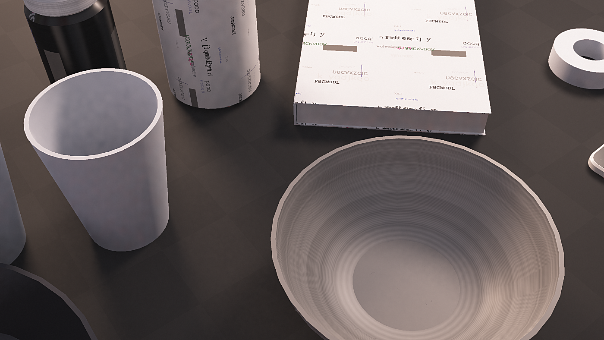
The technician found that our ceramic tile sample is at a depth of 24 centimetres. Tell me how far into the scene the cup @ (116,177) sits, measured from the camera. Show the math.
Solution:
Actual size: about 7.9 cm
Endpoints: (60, 189), (163, 123)
Size in pixels = sqrt((163 - 60)^2 + (189 - 123)^2) = 122 px
Focal length: about 660 px
Depth = focal length * actual size / size in pixels = 660 * 7.9 / 122 = 42.7 cm
